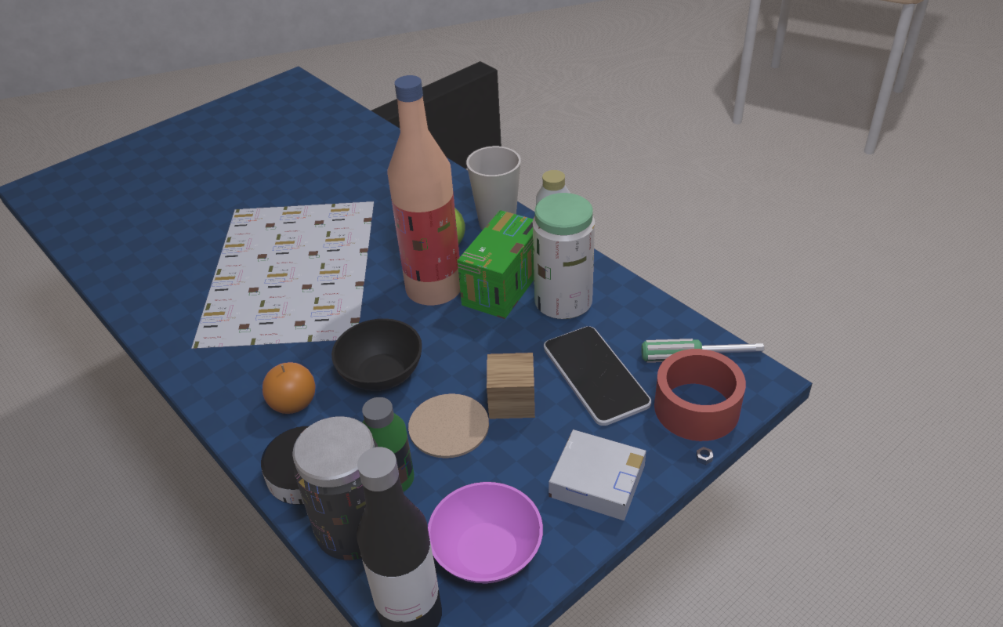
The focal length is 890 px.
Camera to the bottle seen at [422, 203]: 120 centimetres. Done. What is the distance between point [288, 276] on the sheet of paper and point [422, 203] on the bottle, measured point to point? Roughly 30.8 centimetres
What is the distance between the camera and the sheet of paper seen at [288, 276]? Roughly 138.9 centimetres
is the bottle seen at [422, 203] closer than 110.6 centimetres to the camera No
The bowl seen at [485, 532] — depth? Roughly 102.6 centimetres
